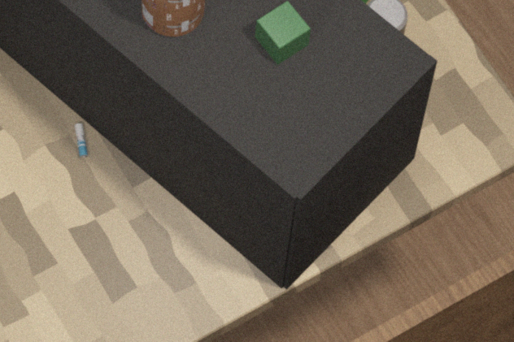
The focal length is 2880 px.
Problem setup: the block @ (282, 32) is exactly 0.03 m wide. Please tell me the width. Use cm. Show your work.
Real size = 3.0 cm (given)
There's nothing to calculate: the width is 3.0 cm.
